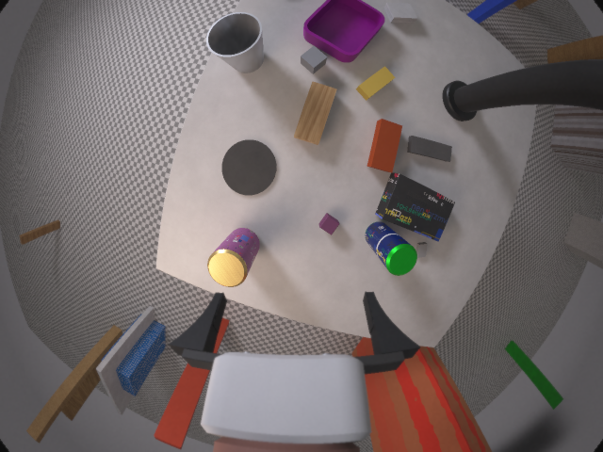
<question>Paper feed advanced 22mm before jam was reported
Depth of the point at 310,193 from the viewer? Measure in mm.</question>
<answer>425</answer>
